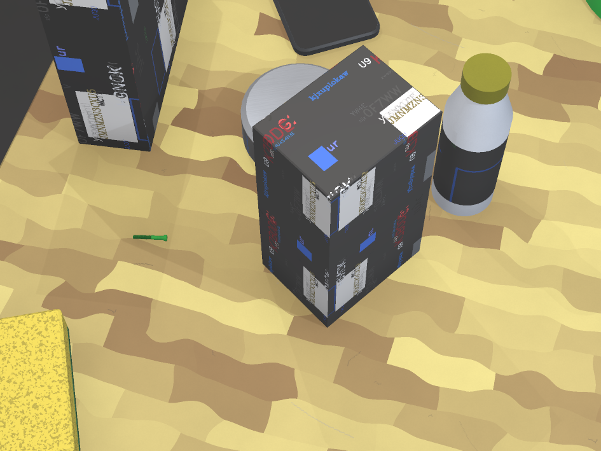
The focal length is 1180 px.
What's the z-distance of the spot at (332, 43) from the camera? Seen from the camera, the spot at (332, 43) lies at a depth of 35.5 inches.
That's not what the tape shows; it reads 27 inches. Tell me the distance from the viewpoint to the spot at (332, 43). The distance between the lens and the spot at (332, 43) is 27 inches.
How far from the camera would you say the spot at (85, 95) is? Seen from the camera, the spot at (85, 95) lies at a depth of 24.3 inches.
